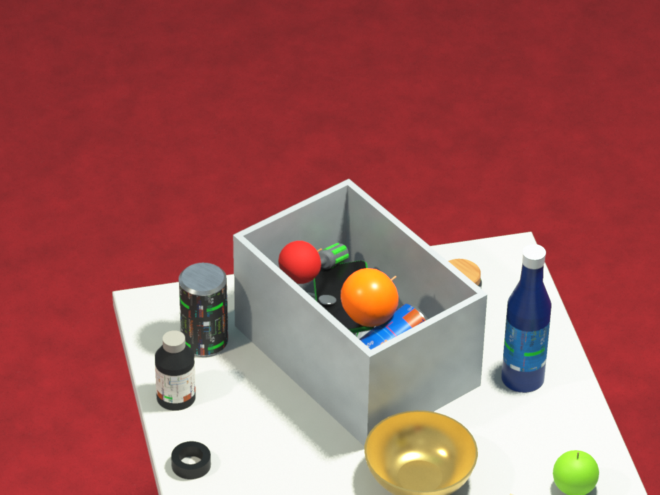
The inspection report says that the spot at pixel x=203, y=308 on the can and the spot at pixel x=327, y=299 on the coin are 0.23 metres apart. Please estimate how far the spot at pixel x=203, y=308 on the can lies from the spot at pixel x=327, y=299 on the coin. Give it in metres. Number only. 0.23
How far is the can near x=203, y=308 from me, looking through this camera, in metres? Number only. 4.57
